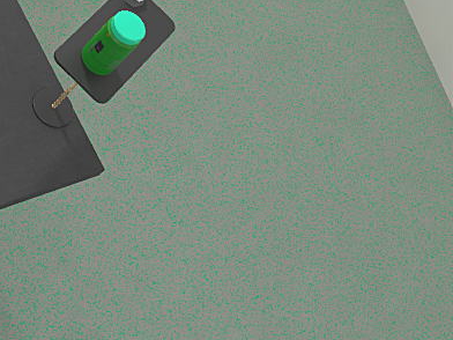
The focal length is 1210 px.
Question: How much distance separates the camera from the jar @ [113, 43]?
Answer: About 1.99 meters

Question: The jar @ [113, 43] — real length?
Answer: About 0.12 meters

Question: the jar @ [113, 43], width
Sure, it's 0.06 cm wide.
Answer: About 0.06 meters, going by the photo. Is 0.06 cm a typo?

